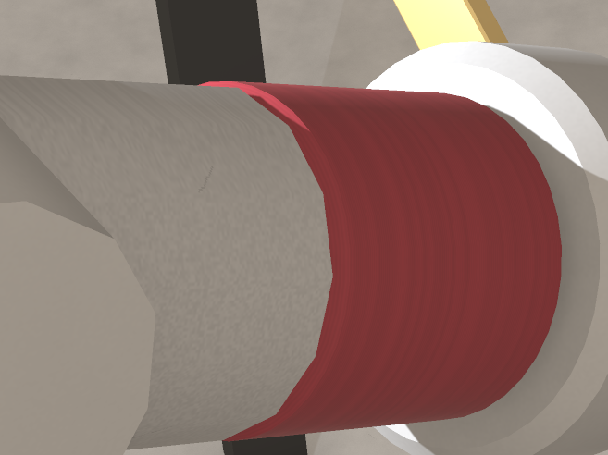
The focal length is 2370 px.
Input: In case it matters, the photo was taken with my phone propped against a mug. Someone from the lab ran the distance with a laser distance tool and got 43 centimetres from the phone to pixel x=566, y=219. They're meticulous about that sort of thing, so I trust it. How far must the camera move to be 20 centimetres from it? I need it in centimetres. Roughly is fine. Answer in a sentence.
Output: Going by the figure you gave, it's 23 centimetres.
